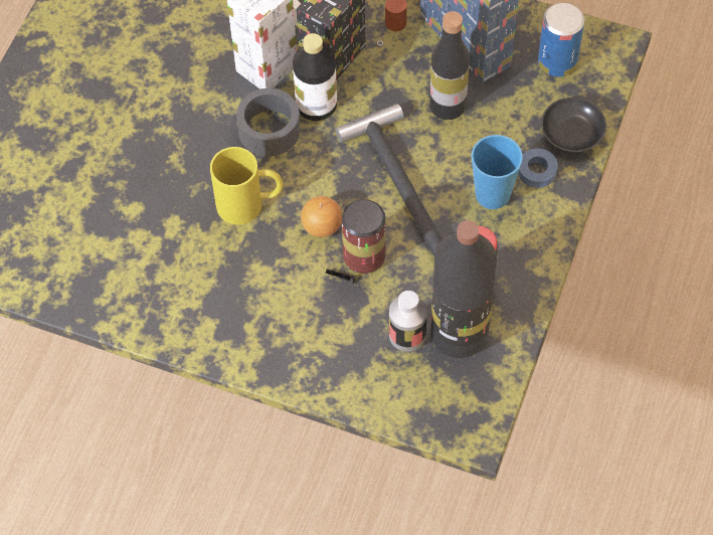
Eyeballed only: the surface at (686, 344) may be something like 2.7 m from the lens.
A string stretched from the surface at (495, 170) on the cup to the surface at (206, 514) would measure 1.06 m.
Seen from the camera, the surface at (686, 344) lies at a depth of 3.58 m.
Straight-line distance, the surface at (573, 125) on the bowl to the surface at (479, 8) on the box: 0.26 m.
